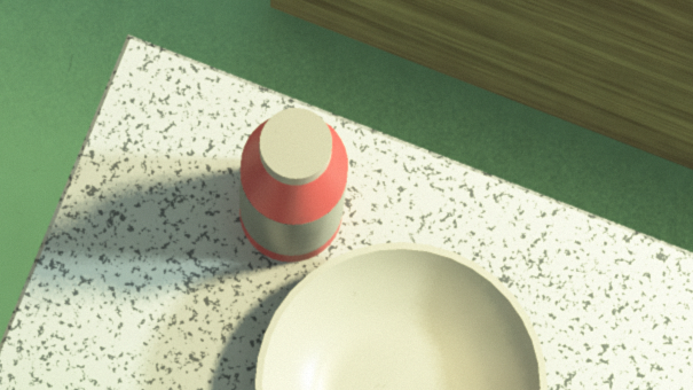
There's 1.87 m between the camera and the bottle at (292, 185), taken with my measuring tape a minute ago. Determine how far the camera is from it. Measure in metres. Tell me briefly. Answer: Using the given value, 1.87 m.
